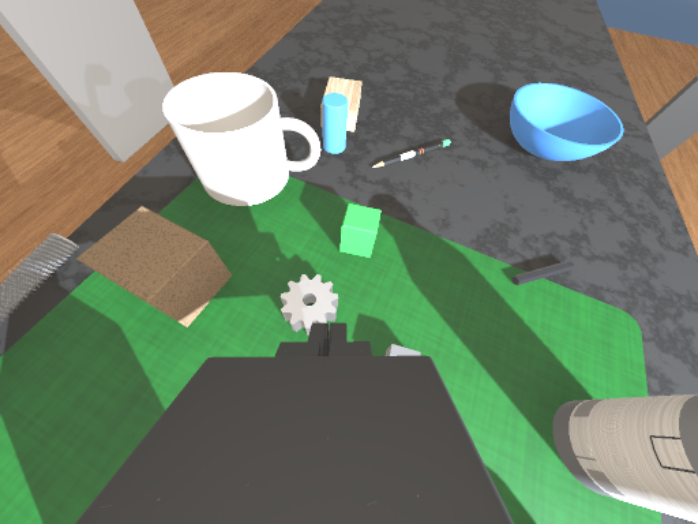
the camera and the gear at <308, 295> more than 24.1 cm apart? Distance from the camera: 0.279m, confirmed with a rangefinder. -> yes
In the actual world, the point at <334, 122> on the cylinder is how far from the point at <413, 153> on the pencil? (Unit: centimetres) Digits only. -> 13.5
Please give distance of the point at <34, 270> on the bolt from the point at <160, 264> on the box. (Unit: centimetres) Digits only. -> 15.6
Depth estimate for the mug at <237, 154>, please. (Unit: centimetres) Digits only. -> 29.2
